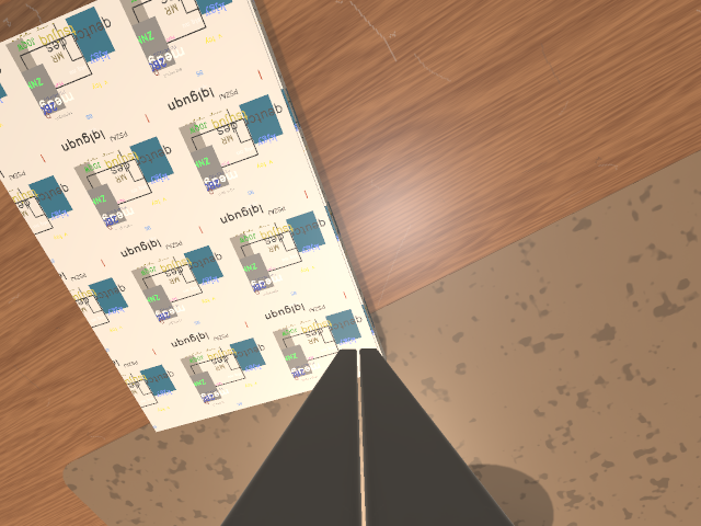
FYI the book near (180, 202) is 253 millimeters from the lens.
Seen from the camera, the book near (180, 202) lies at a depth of 253 millimeters.
